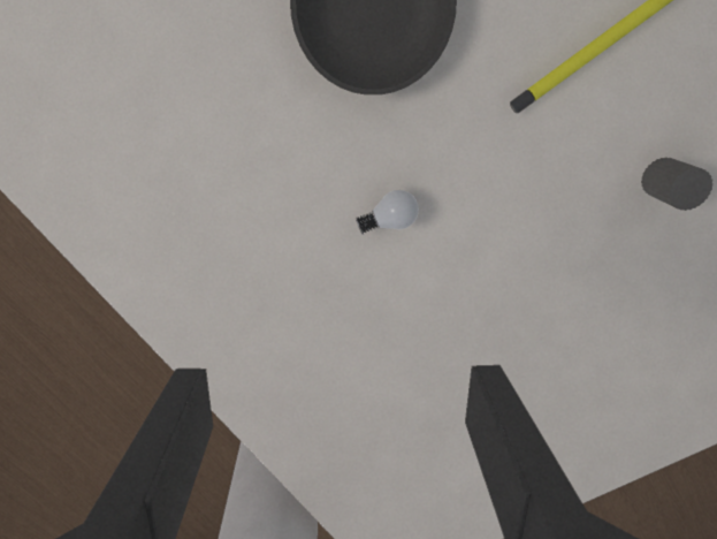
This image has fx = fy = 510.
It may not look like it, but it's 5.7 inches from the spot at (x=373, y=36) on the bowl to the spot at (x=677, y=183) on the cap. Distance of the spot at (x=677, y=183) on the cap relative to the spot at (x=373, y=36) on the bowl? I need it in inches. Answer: 5.7 inches
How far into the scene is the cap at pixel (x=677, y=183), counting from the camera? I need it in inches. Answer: 8.6 inches
